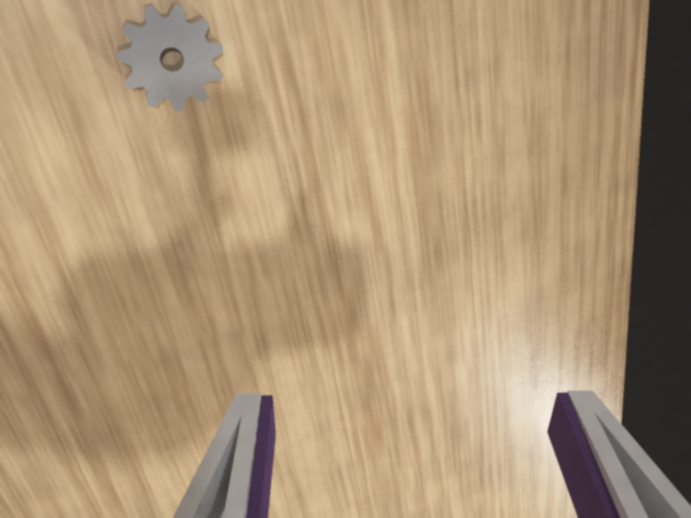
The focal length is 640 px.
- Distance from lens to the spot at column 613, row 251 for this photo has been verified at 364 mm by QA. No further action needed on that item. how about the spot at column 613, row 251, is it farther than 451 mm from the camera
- No
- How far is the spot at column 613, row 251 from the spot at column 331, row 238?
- 169 mm
